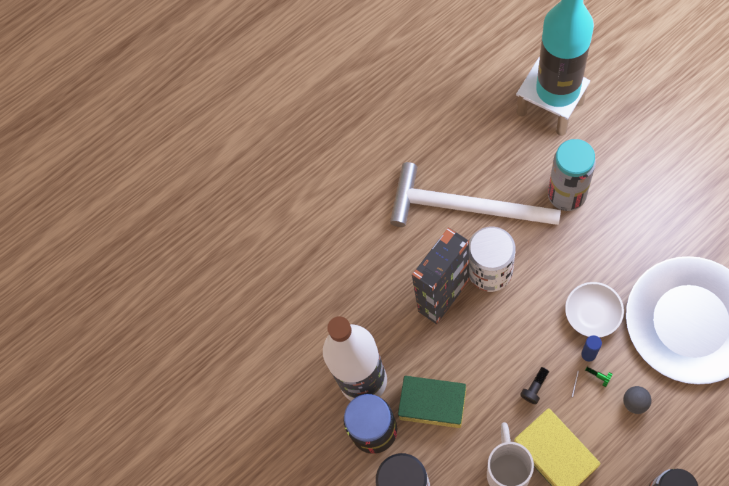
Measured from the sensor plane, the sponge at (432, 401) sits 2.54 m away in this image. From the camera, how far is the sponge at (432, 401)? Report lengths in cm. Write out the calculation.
Distance from the camera: about 254.0 cm (as stated)
There's nothing to calculate: the depth is 254.0 cm.
